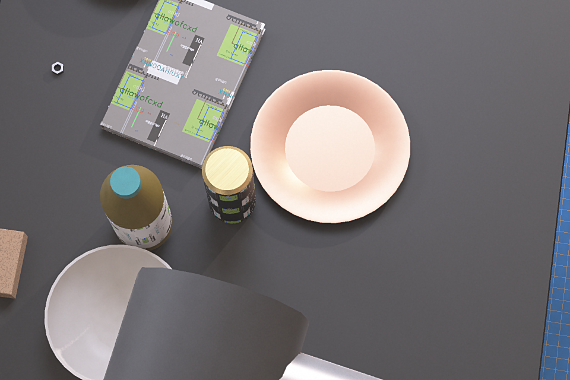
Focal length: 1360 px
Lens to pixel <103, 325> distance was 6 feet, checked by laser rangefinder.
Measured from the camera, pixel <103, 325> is 6 feet away.
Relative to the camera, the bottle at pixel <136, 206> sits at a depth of 6 feet.
